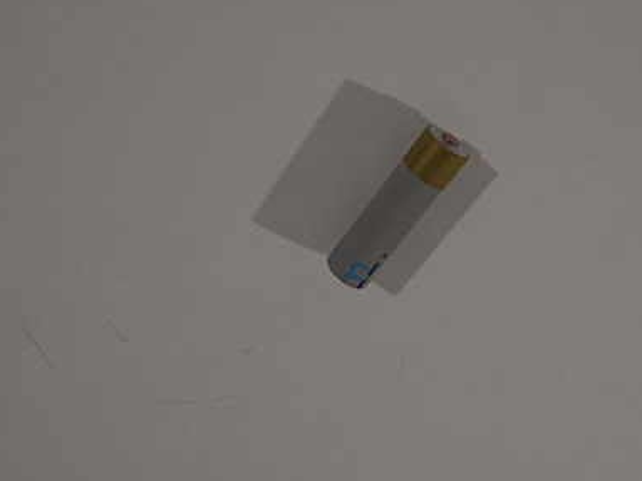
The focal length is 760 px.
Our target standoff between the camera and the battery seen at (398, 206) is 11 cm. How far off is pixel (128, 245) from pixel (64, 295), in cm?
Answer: ~3 cm.
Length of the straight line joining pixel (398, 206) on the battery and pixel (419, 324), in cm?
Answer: ~5 cm.
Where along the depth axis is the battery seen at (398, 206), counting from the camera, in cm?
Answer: ~20.5 cm.
